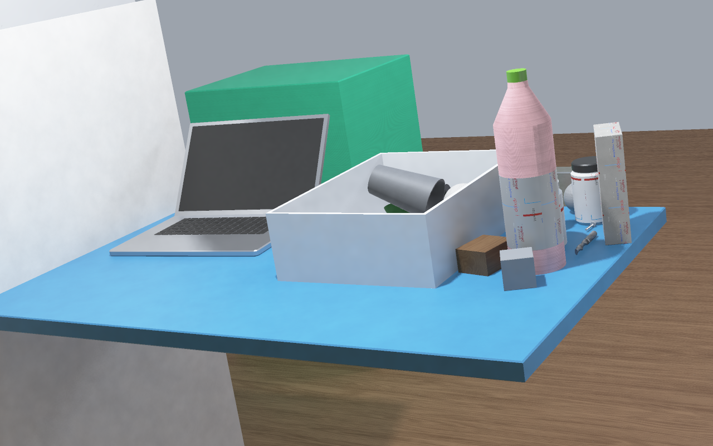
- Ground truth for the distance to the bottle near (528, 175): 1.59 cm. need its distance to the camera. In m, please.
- That 1.59 cm doesn't fit this picture. I'd estimate 1.59 m.
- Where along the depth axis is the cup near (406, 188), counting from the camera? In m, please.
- approx. 1.73 m
